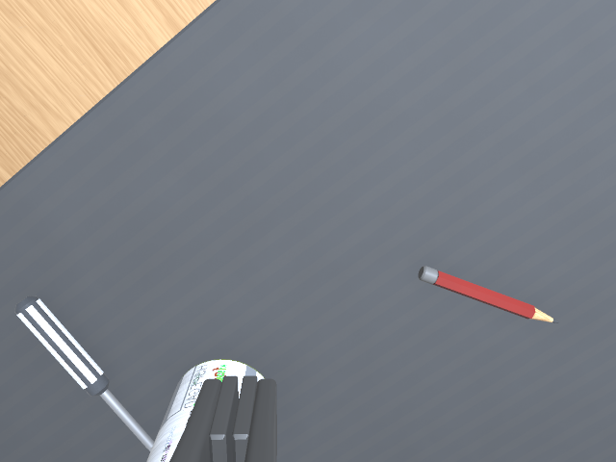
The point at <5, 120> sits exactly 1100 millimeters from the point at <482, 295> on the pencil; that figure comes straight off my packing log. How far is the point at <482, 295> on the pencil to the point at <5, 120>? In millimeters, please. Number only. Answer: 1100
